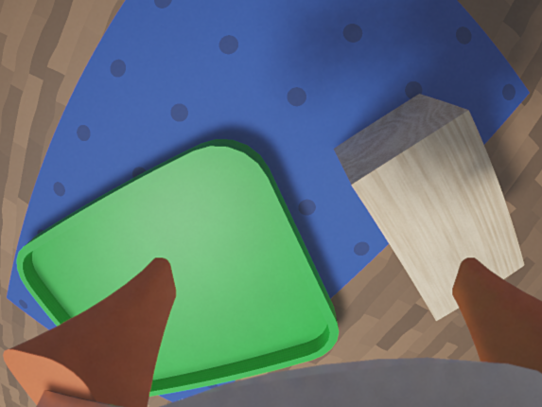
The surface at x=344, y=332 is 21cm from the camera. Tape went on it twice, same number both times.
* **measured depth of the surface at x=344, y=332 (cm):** 21
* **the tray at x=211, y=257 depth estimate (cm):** 18.7
